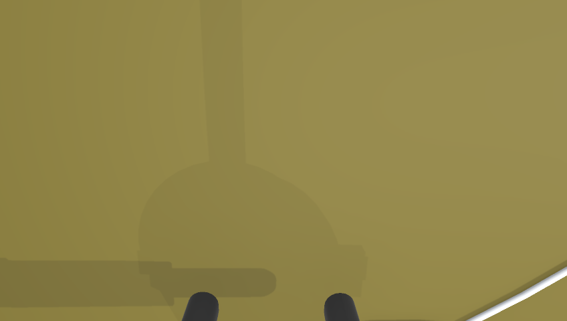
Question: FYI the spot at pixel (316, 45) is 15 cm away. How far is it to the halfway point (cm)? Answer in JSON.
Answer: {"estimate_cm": 7.5}

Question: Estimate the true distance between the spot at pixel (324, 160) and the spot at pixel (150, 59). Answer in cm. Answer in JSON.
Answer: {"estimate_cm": 8.7}

